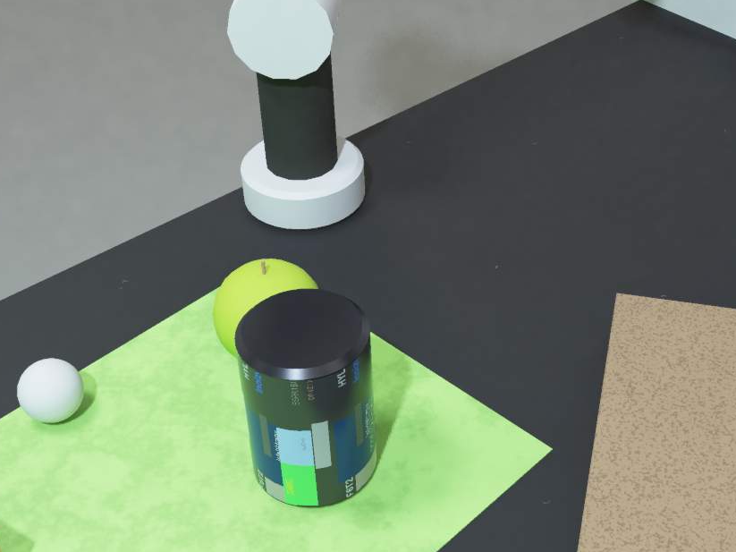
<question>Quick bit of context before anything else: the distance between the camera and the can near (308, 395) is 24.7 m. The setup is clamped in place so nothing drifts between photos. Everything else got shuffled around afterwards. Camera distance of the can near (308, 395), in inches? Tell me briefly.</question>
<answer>I think there's been a mix-up: it looks like 24.7 inches, not 24.7 m.</answer>
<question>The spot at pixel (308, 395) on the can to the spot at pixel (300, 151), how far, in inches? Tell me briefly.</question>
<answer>I'd say 11.5 inches.</answer>
